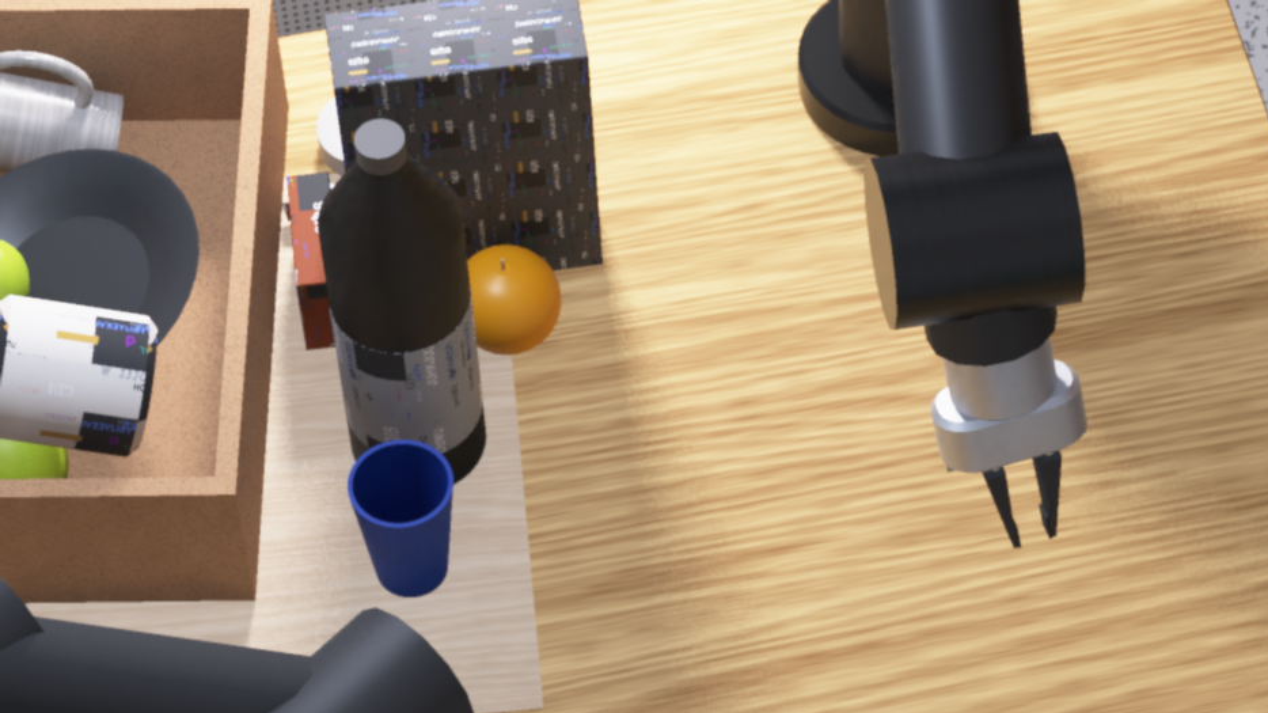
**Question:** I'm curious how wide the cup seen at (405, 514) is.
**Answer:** Close to 0.06 m.

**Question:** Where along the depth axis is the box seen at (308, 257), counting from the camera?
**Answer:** Maybe 2.93 m.

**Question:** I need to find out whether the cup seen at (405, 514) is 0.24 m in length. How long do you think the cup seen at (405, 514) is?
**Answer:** 0.1 m, roughly.

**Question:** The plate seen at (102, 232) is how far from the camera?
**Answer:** Roughly 2.94 m from the viewpoint.

